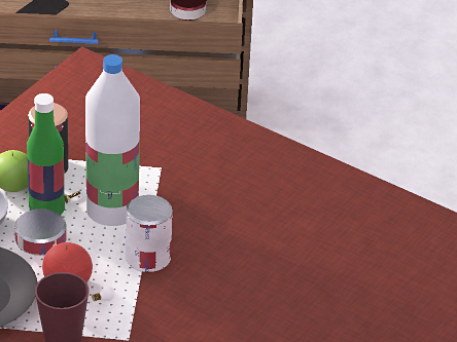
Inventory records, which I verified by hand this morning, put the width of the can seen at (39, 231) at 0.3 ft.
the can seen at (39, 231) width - 0.3 ft
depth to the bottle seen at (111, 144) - 11.3 ft
